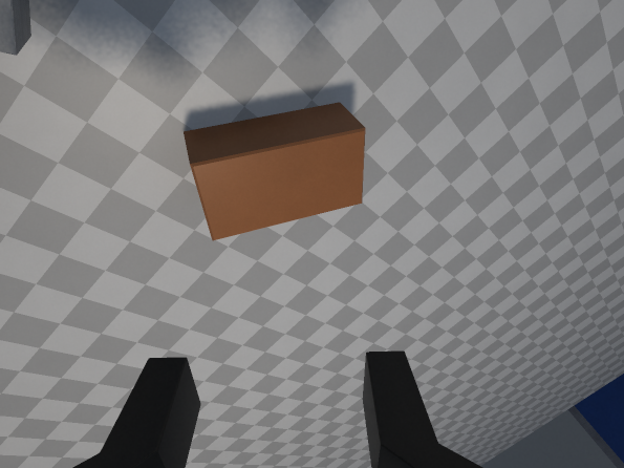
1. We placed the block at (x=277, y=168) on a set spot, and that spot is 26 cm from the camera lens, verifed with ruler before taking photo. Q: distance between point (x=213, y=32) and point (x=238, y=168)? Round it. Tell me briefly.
8 cm
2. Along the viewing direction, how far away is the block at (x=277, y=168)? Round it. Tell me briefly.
26 cm, as you mentioned.
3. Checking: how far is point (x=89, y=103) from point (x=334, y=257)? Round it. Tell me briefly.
25 cm
